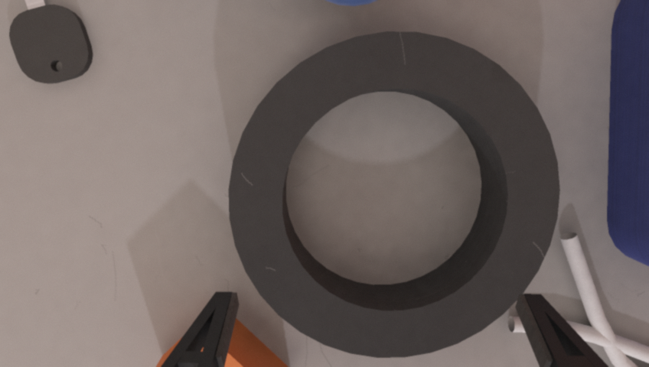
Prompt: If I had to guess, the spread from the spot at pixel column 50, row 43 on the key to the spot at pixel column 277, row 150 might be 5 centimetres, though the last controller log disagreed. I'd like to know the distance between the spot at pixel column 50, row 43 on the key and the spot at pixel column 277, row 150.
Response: ~9.1 centimetres

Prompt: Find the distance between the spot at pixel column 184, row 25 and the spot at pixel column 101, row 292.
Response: It's about 10.8 centimetres.

